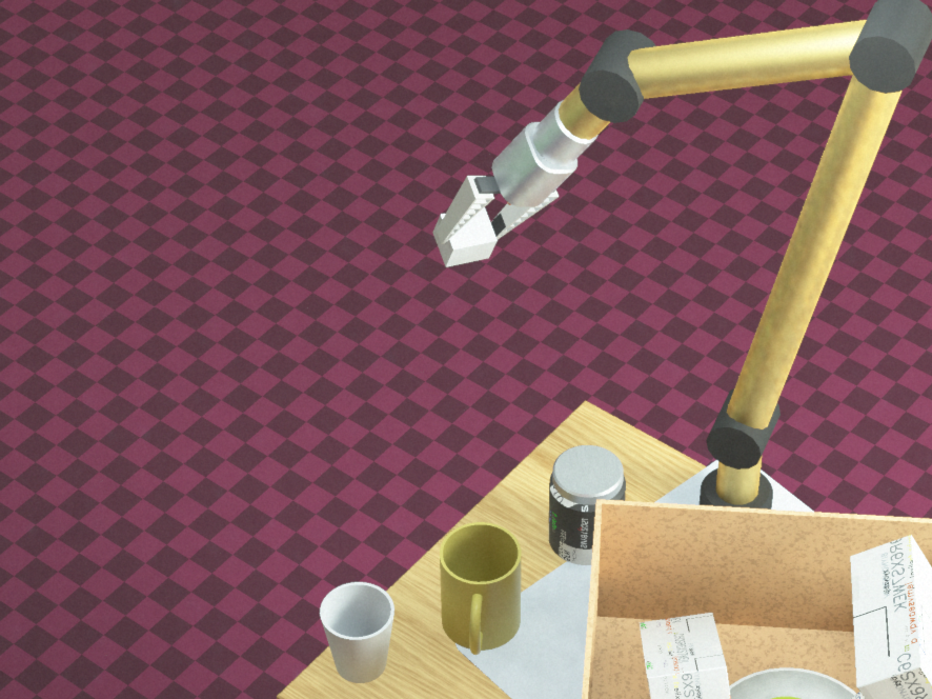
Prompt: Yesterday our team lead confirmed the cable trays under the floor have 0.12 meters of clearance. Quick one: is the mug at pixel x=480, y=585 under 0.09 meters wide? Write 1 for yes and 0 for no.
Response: 1

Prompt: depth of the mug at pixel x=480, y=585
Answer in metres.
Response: Looks like 2.35 meters.

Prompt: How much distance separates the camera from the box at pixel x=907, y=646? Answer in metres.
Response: Roughly 2.15 meters.

